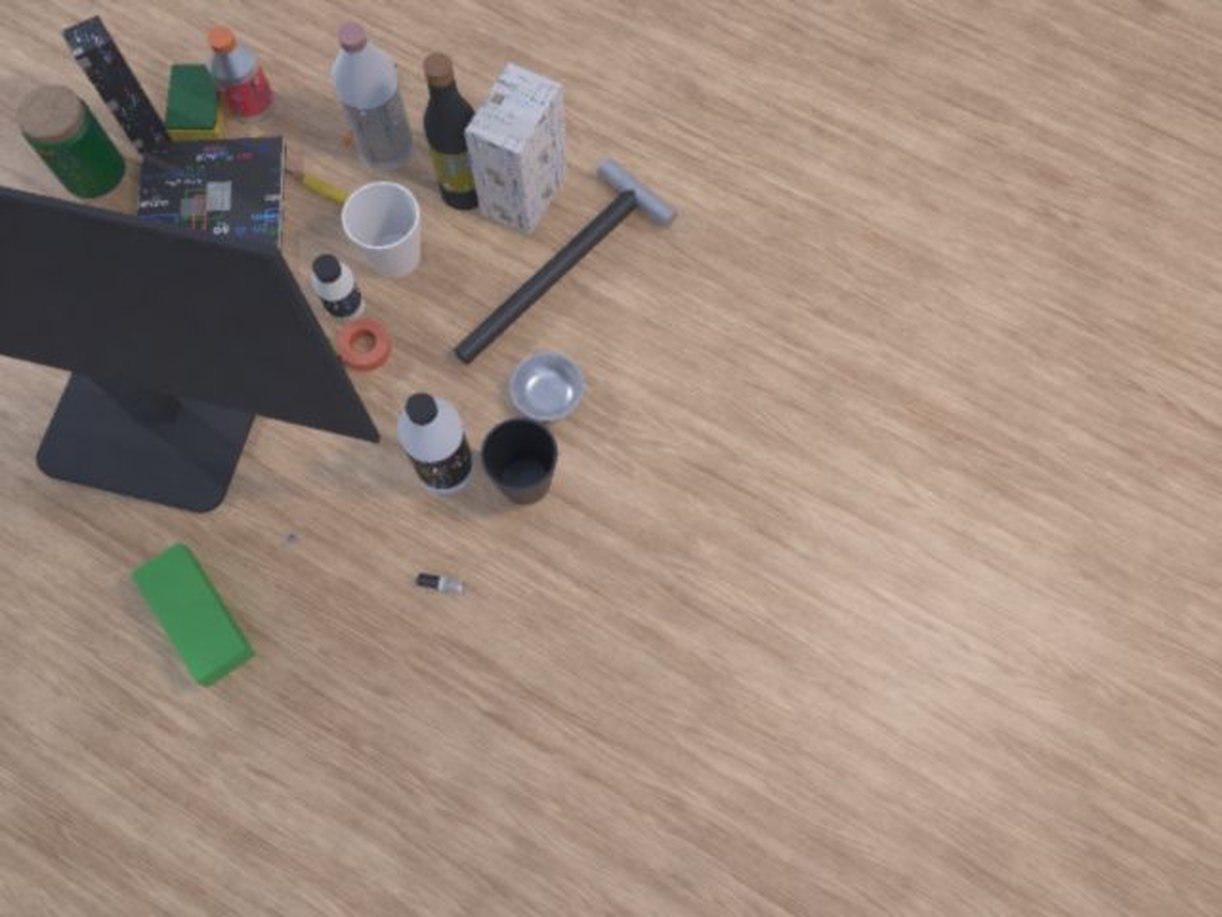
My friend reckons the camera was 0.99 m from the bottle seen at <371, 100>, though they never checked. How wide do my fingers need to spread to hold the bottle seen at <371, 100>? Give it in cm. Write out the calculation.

Distance from the camera ≈ 127.3 cm
Endpoints: (341, 105), (398, 86)
Size in the image = √((398 - 341)² + (105 - 86)²) = 60 px
Focal length ≈ 1130 px
Physical size = distance from the camera × size in the image / focal length = 127.3 × 60 / 1130 = 6.8 cm
